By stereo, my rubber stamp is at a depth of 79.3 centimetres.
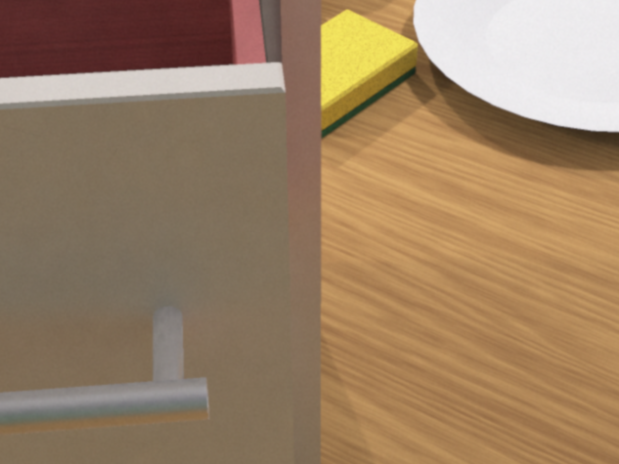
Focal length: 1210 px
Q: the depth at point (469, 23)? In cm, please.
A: 88.7
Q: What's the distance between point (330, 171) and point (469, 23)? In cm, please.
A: 18.9
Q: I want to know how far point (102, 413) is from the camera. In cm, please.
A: 30.5
